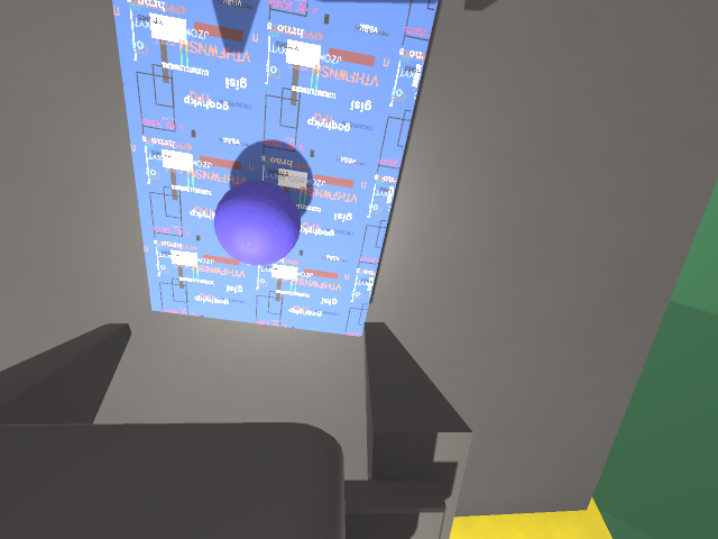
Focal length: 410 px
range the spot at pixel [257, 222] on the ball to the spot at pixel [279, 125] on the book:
0.05 m
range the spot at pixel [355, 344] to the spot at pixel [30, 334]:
0.231 m
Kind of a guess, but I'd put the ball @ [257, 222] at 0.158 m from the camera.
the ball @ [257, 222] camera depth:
0.173 m
